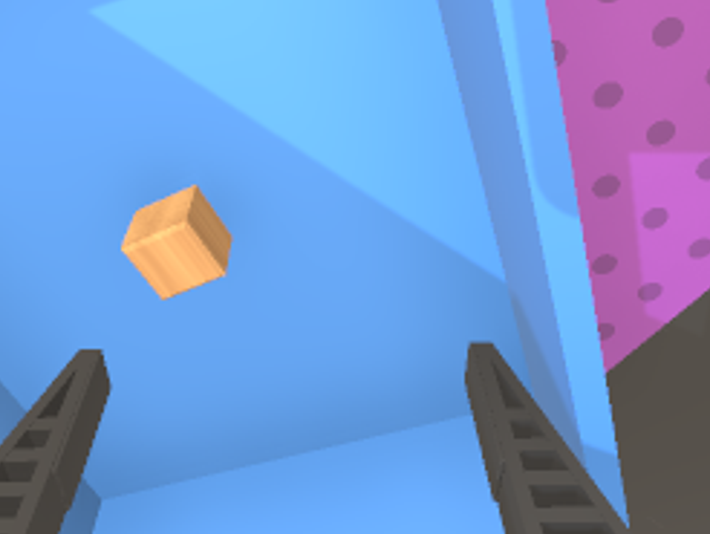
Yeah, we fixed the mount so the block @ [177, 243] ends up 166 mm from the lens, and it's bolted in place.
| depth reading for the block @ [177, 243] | 166 mm |
